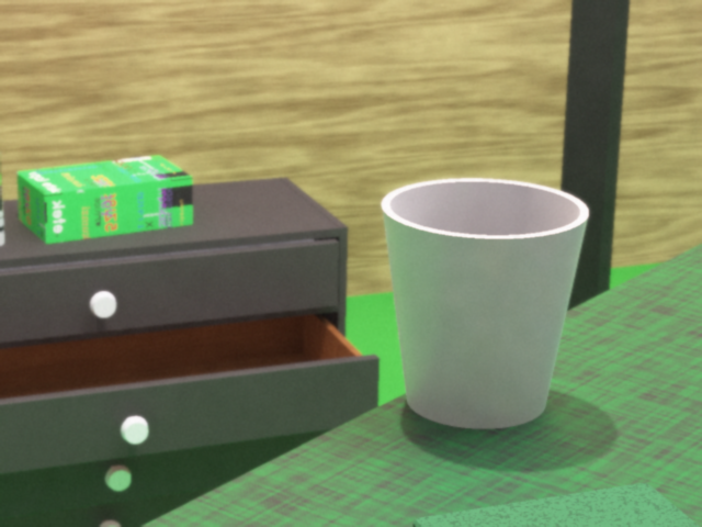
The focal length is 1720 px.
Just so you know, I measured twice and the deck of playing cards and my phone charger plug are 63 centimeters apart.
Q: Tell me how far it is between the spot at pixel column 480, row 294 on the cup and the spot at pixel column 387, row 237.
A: 5 centimeters
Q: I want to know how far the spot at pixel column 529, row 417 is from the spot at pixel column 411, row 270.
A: 8.3 centimeters
